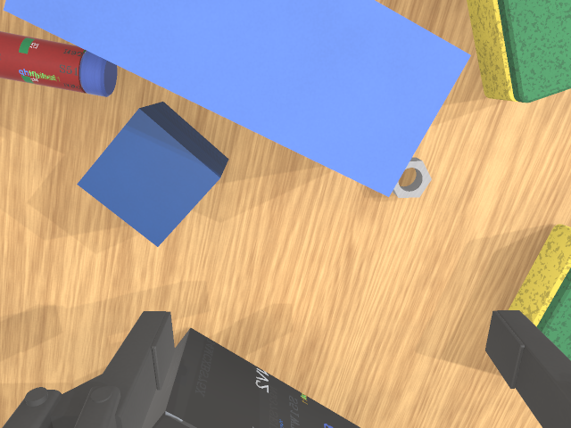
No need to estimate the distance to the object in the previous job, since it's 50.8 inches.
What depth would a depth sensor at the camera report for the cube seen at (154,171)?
about 6.1 inches

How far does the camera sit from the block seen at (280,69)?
about 4.9 inches

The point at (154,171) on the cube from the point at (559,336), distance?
about 7.2 inches

